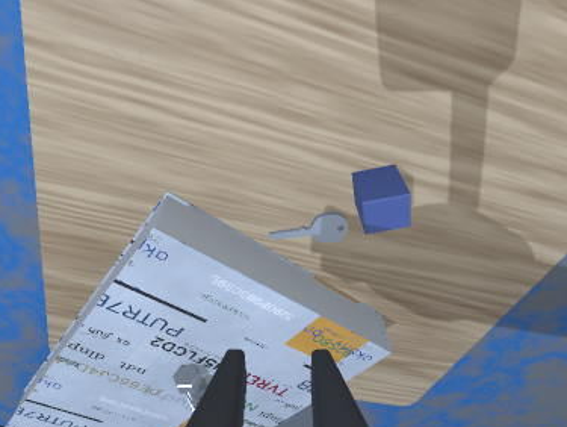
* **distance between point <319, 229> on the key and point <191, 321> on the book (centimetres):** 9.2
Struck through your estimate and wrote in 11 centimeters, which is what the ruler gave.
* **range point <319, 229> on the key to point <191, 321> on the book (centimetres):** 11
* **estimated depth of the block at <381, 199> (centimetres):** 21.7
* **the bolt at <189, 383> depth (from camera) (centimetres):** 27.9
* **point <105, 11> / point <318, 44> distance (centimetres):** 10.5
